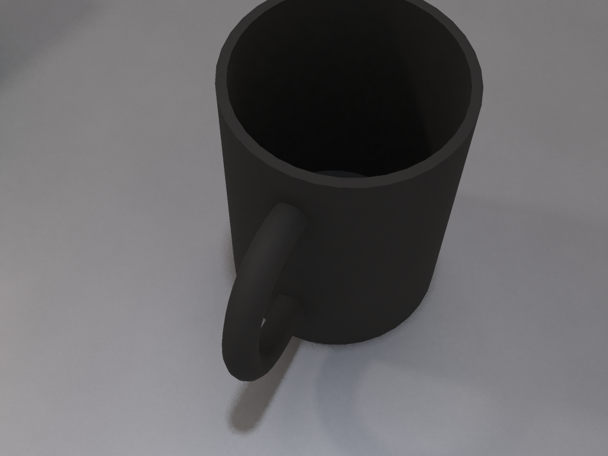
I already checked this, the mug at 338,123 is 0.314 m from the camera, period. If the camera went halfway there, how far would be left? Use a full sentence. That would be 0.157 m.
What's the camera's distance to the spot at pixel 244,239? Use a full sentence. The camera depth at the spot at pixel 244,239 is 0.277 m.
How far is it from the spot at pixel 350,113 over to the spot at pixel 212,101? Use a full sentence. Going straight from the spot at pixel 350,113 to the spot at pixel 212,101 covers 0.074 m.
